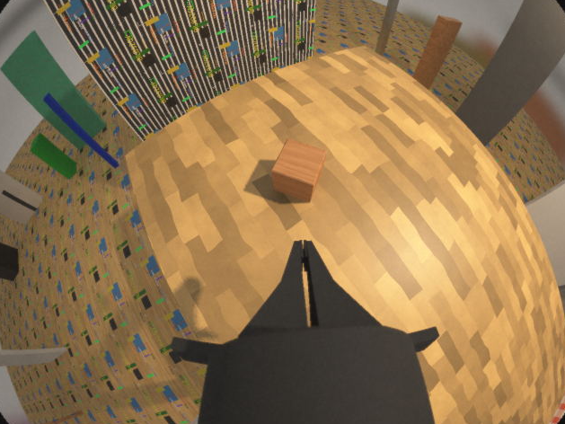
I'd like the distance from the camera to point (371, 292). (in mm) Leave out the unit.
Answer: 258
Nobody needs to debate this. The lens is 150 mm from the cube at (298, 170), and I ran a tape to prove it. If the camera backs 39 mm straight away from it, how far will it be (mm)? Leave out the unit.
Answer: 189
